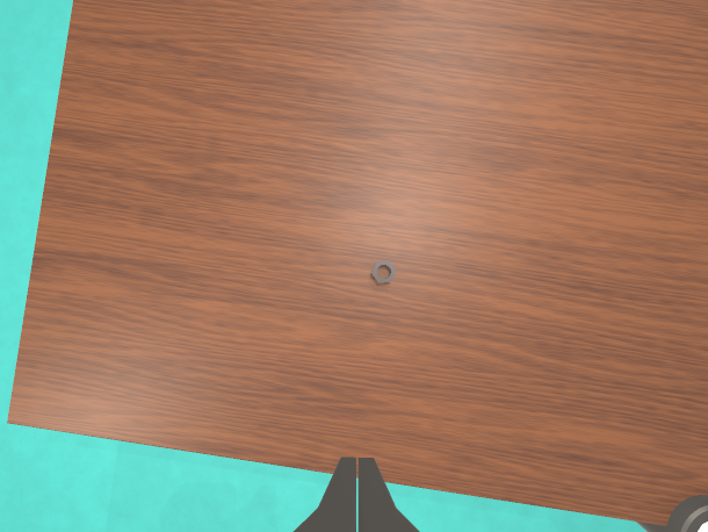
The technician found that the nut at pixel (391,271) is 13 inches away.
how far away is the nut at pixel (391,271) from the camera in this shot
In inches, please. The camera is 13 inches from the nut at pixel (391,271).
